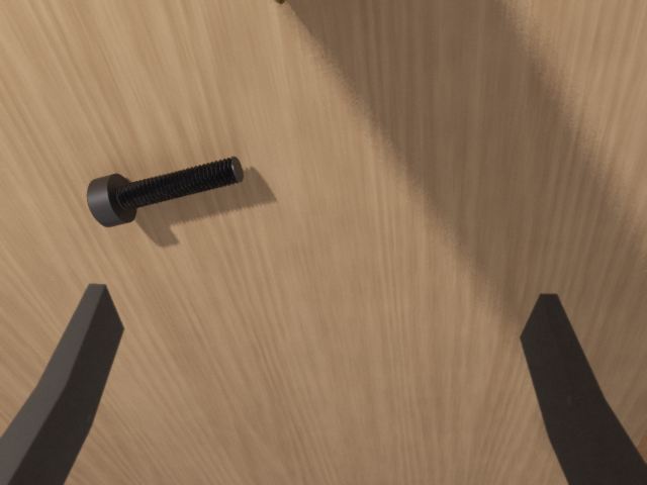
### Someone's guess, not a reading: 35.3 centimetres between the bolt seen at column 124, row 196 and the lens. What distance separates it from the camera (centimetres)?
39.7 centimetres

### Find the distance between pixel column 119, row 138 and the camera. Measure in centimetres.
39.3 centimetres

